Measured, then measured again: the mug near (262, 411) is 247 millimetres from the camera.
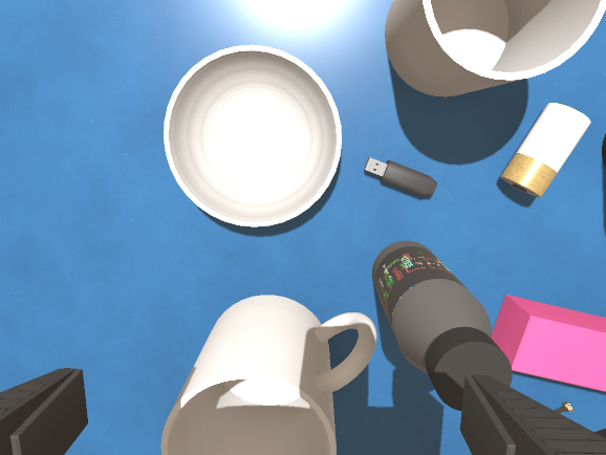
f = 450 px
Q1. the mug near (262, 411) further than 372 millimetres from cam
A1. No

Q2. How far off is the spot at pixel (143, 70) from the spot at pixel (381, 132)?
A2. 120 millimetres

